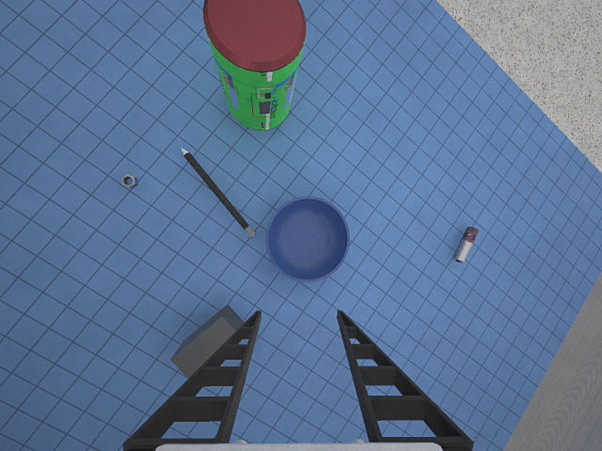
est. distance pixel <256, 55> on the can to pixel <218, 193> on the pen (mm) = 140
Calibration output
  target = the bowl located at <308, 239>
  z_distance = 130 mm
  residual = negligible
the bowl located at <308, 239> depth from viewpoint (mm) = 130
